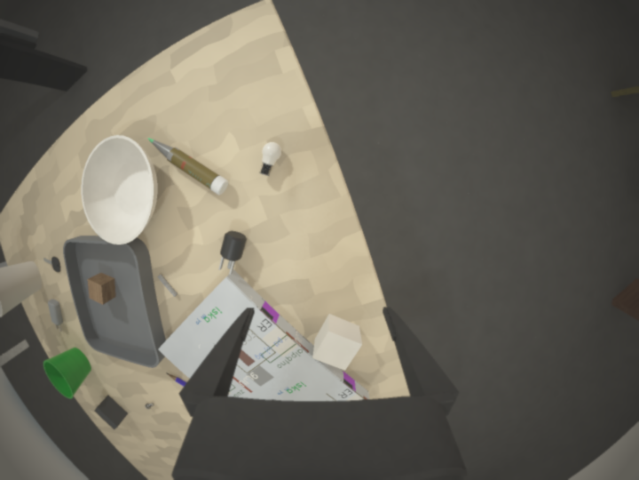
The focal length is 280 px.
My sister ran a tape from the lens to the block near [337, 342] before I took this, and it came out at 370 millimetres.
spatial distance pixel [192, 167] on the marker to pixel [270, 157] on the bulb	115 millimetres
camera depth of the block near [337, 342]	370 millimetres
